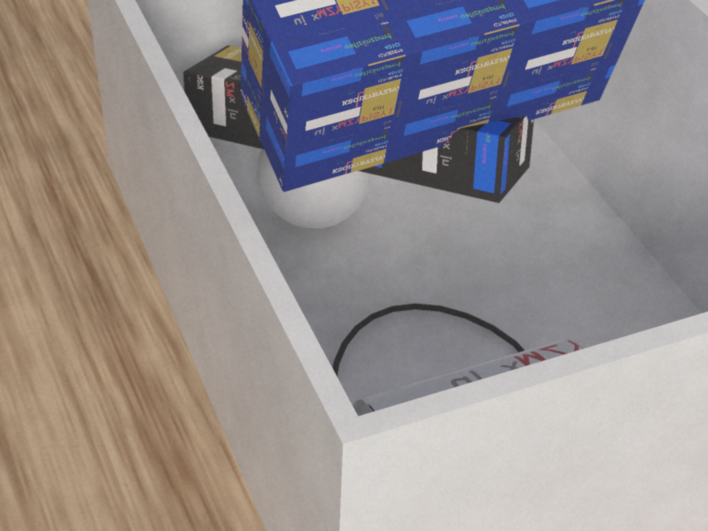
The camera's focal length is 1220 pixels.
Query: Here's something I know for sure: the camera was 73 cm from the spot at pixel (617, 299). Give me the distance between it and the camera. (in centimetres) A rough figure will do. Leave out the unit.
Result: 73
